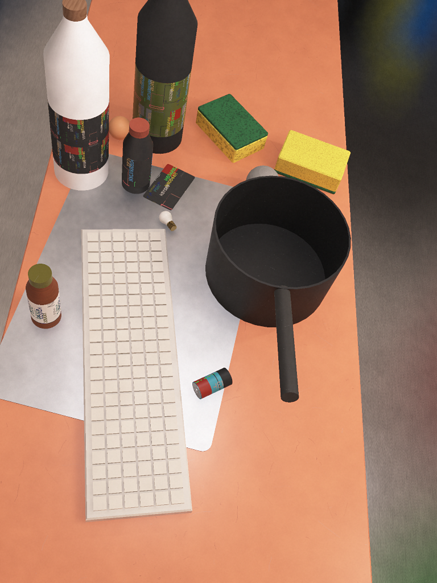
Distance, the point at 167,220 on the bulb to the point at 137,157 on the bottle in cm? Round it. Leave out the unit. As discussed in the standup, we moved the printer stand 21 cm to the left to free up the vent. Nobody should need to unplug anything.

11

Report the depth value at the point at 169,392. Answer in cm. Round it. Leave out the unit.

89

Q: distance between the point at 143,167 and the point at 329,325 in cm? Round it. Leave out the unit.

38

